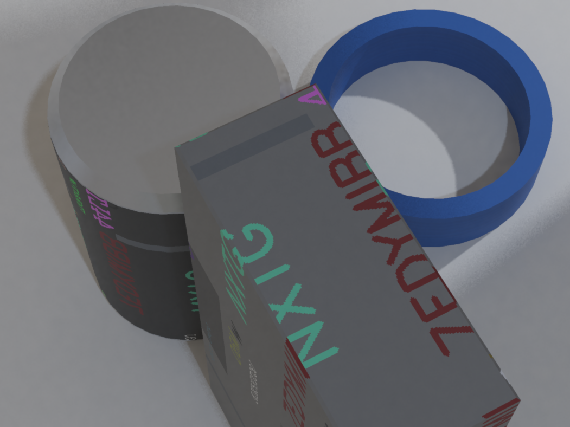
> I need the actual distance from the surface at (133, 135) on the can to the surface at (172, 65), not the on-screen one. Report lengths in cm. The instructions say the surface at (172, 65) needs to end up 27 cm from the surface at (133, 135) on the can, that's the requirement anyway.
About 2.7 cm apart.
